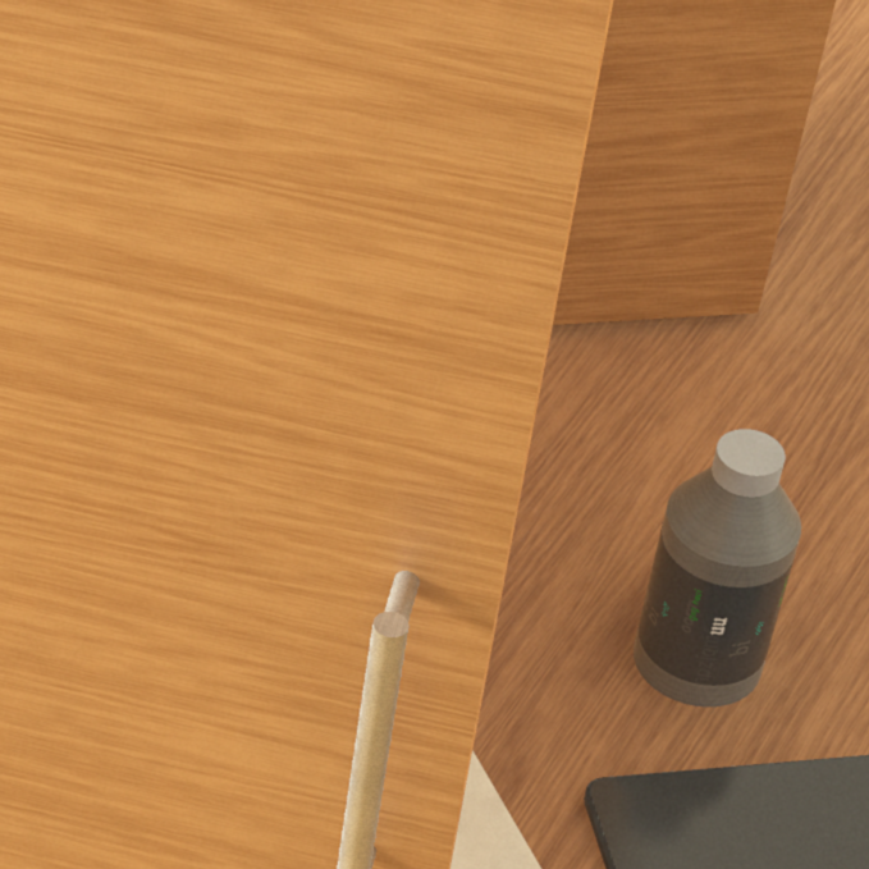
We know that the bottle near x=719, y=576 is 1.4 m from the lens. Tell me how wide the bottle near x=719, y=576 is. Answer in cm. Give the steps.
Depth ≈ 140.0 cm, as given
Endpoints: (655, 551), (785, 583)
Size in pixels = sqrt((785 - 655)^2 + (583 - 551)^2) = 134 px
Focal length ≈ 3030 px
Real size = depth * size in pixels / focal length = 140.0 * 134 / 3030 = 6.2 cm
